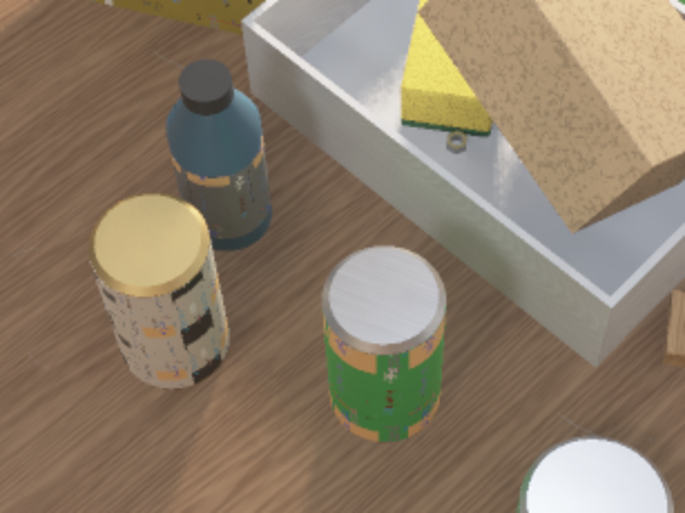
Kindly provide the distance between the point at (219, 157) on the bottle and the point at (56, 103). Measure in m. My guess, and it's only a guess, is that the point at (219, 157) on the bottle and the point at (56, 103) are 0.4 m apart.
0.197
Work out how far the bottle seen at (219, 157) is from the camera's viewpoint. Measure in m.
0.868
